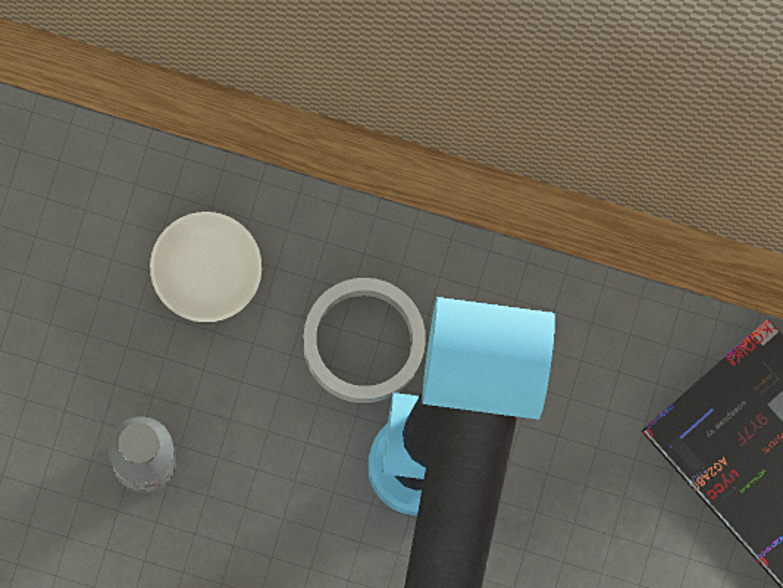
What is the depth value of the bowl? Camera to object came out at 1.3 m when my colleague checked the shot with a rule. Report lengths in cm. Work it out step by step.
Distance from the camera ≈ 130.0 cm (as stated)
No estimate is needed, so the answer is 130.0 cm.
